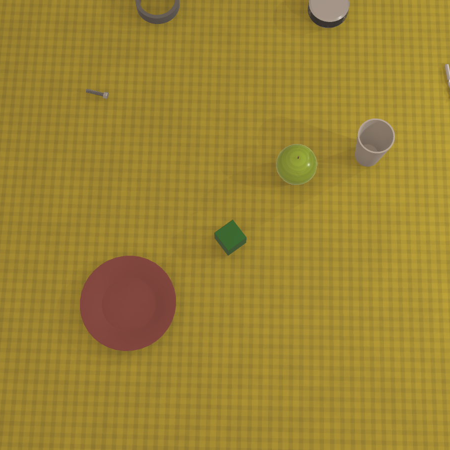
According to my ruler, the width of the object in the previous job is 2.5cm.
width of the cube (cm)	5
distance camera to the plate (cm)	158
